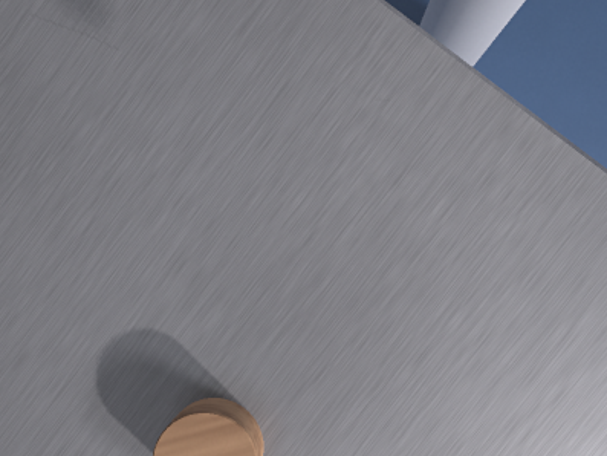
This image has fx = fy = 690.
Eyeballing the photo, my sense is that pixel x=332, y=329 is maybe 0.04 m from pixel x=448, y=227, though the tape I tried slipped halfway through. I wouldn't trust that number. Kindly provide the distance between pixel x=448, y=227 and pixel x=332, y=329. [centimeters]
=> approx. 5.2cm
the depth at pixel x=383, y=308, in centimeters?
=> approx. 23.1cm
